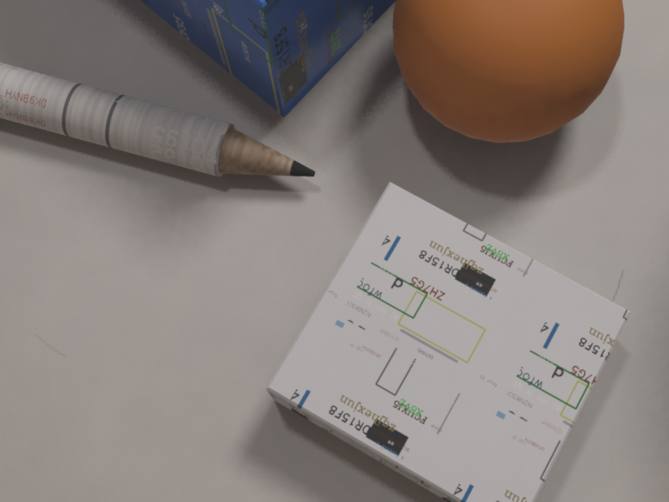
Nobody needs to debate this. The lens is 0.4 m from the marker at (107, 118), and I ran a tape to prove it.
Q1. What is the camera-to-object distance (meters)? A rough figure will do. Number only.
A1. 0.4

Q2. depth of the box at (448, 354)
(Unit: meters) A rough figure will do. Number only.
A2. 0.36

